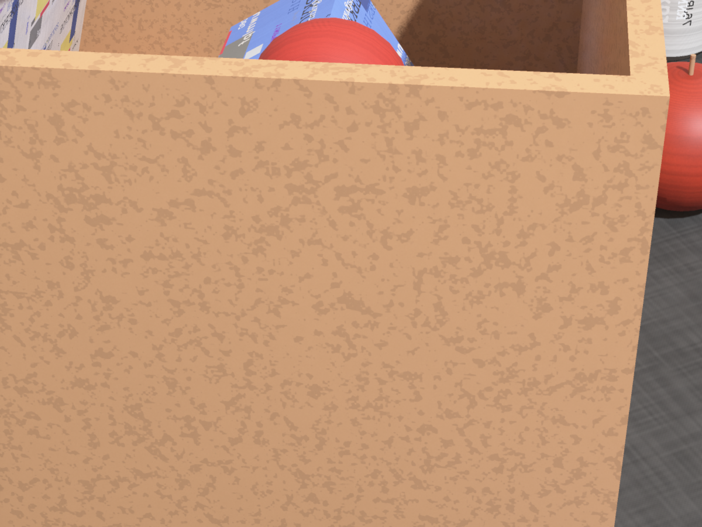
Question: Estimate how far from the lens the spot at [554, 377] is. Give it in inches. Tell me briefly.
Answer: 16.9 inches.

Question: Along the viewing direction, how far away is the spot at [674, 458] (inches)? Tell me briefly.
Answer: Approximately 22.4 inches.

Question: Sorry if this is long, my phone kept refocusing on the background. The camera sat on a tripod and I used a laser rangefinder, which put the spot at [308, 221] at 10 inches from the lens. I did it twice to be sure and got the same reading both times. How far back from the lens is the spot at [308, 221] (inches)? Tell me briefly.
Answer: 10 inches from the camera.

